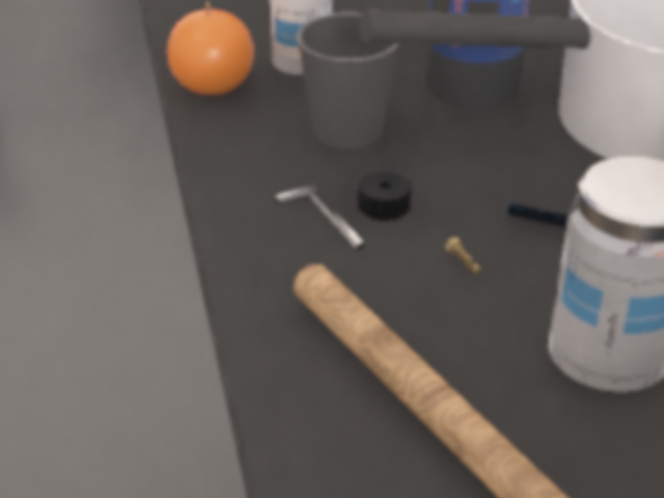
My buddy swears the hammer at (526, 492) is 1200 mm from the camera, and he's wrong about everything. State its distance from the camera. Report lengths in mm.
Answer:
Approx. 615 mm.
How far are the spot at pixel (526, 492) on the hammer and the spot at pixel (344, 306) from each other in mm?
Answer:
Approx. 172 mm.
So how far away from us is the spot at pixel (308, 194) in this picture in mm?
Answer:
Approx. 865 mm.
